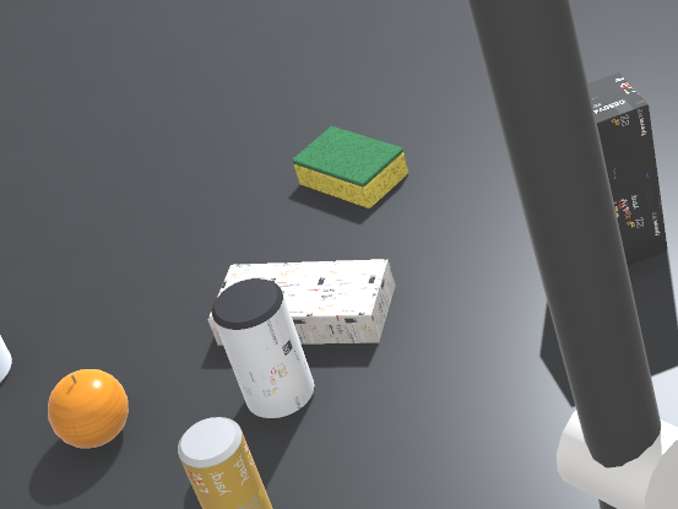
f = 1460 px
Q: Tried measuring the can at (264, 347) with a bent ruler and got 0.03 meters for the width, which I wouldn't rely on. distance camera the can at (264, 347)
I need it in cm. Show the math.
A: Physical span ≈ 6.5 cm
Edge pixels: (229, 361), (297, 336)
Span in pixels = √((297 − 229)² + (361 − 336)²) = 72 px
Distance from the camera = focal length × physical span / span in pixels = 1460 × 6.5 / 72 = 131.8 cm
